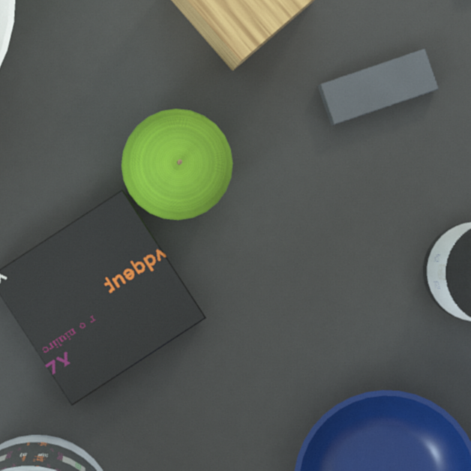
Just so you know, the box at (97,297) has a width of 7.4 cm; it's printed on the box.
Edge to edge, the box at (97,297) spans 7.4 cm.
